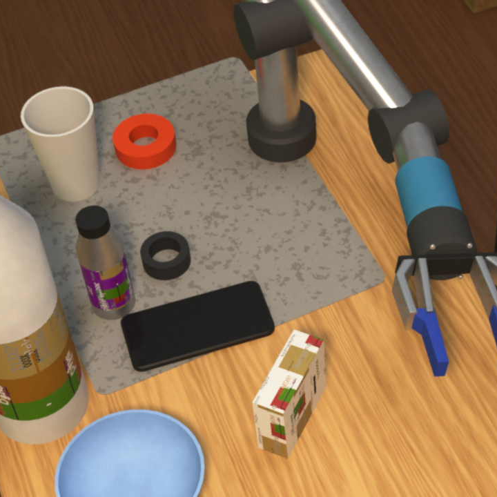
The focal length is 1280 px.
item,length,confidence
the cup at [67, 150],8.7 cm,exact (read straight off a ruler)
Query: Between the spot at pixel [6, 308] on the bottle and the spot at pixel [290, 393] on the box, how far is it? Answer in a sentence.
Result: The 3D distance between the spot at pixel [290, 393] on the box and the spot at pixel [6, 308] on the bottle comes to 18.3 cm.
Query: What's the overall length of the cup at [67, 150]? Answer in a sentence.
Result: The span of the cup at [67, 150] along its longest direction is 8.7 cm.
